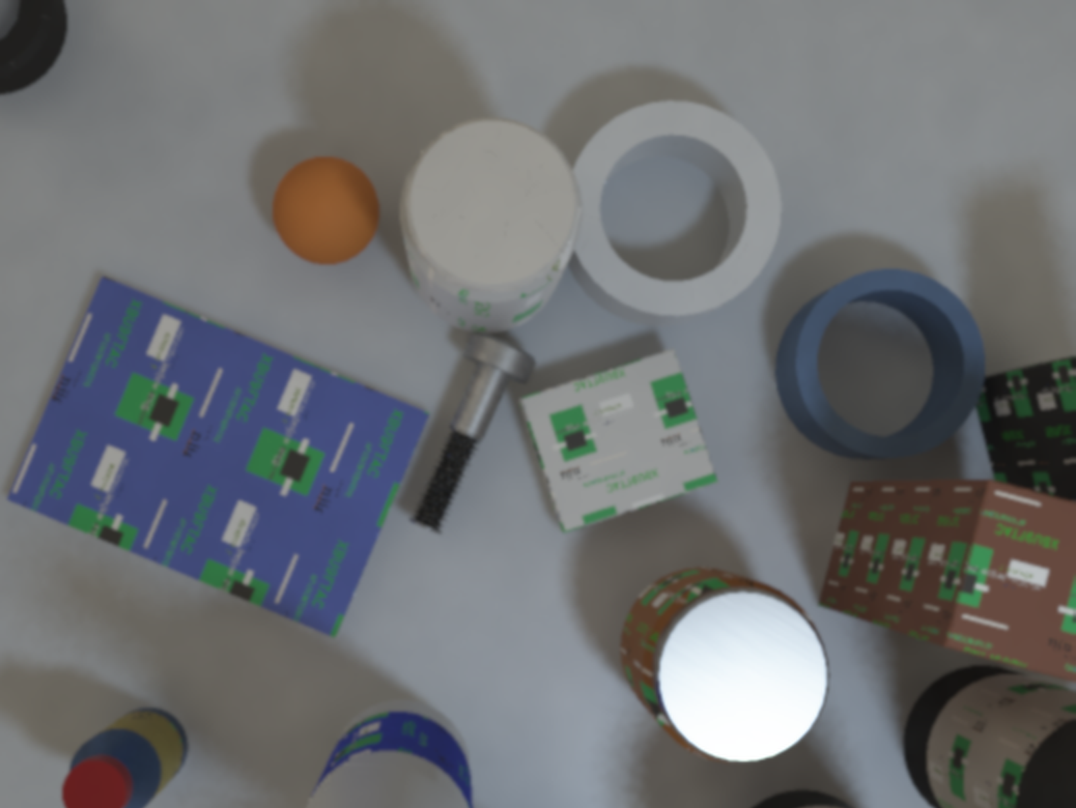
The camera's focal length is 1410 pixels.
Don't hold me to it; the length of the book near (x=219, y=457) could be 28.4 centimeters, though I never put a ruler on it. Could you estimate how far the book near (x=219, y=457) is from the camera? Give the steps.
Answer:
Physical span ≈ 19.1 cm
Edges: (55, 388), (381, 525)
Apparent span = √((381 - 55)² + (525 - 388)²) = 354 px
Distance from the camera = focal length × physical span / apparent span = 1410 × 19.1 / 354 = 76.1 cm
